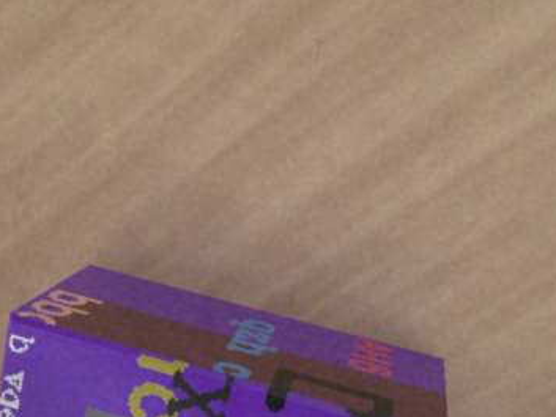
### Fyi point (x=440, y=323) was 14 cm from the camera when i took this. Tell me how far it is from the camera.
14 cm

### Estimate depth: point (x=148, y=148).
14.3 cm

